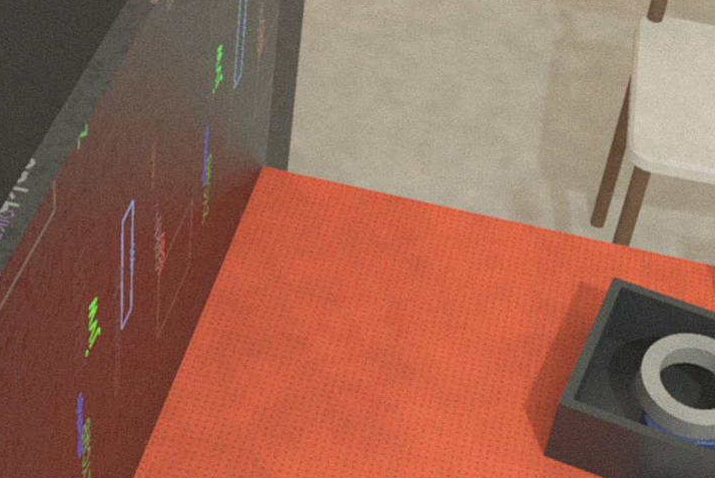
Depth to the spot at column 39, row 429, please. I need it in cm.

106.8 cm.

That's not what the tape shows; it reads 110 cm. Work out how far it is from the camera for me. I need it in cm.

110 cm.

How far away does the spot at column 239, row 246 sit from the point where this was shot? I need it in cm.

173.5 cm.

